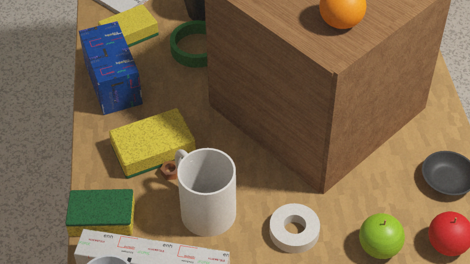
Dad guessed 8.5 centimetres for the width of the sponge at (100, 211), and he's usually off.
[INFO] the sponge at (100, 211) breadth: 6.1 centimetres.
